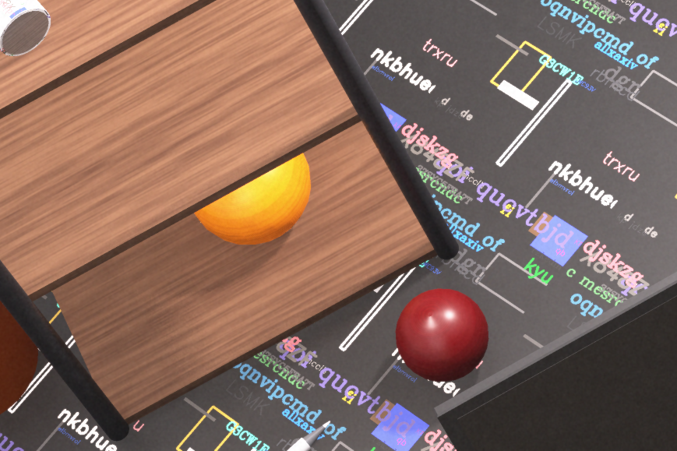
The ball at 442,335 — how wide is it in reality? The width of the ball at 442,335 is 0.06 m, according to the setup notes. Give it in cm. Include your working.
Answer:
Real size = 6.0 cm (from the question)
There's nothing to calculate: the width is 6.0 cm.
